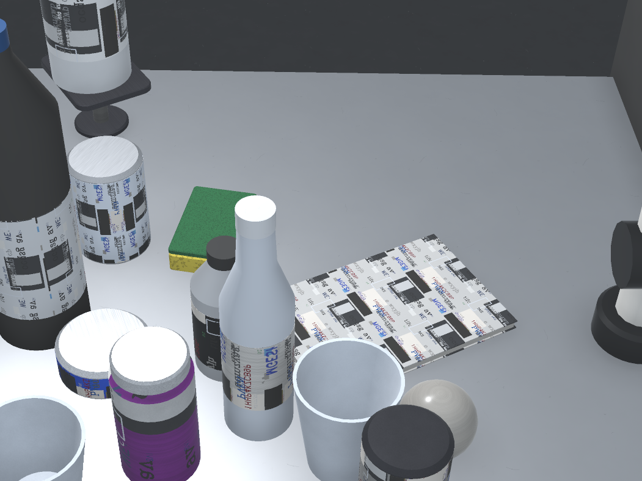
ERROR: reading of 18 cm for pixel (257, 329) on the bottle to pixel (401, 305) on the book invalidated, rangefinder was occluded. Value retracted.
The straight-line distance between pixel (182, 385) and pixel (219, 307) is 7 cm.
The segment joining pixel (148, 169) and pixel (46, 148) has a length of 33 cm.
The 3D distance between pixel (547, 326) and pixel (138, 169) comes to 41 cm.
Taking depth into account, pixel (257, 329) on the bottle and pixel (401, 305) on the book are 24 cm apart.
